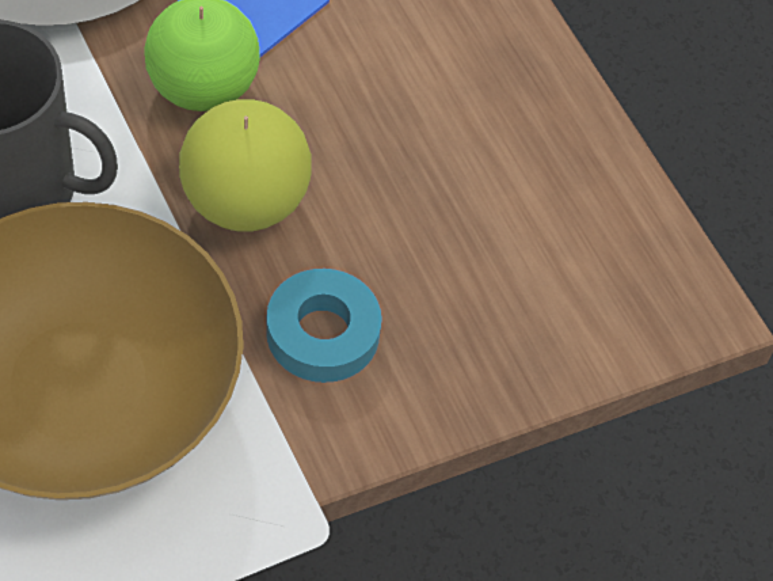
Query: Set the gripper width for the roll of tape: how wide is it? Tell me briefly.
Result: Close to 6.8 cm.
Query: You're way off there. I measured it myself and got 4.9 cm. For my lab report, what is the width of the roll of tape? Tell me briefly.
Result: 4.9 cm wide.
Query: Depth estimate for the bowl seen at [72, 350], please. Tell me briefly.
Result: That's 74.9 cm.
